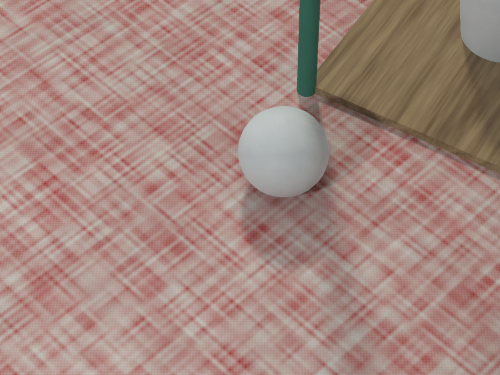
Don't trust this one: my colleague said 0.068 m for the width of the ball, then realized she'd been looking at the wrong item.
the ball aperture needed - 0.055 m
